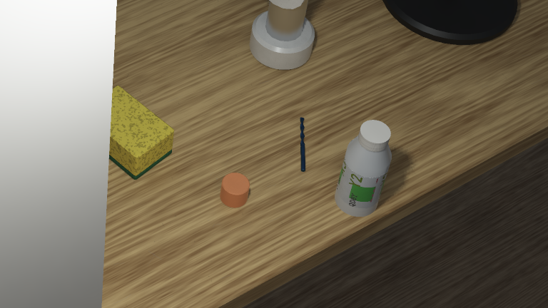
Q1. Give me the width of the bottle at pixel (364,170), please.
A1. Probably around 0.04 m.

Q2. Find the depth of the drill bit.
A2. It's roughly 1.32 m from the lens.

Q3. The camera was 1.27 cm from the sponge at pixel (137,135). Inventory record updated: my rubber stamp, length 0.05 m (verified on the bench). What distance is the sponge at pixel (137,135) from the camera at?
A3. About 1.27 m, going by the photo. Is 1.27 cm a typo?

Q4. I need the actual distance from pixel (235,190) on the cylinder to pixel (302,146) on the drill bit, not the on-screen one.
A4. About 0.11 m apart.

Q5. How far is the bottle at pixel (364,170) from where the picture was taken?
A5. I'd estimate 1.21 m.

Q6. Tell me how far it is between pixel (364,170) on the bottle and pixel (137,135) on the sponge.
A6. It comes to 0.24 m.

